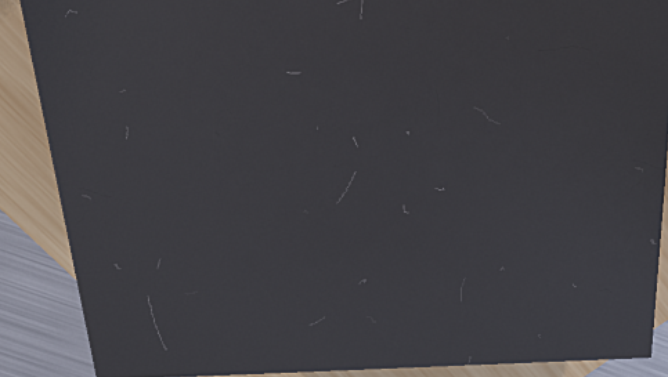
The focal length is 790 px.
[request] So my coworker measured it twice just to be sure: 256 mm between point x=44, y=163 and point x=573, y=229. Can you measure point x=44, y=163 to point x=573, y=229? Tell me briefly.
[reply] Straight-line distance, point x=44, y=163 to point x=573, y=229: 256 mm.
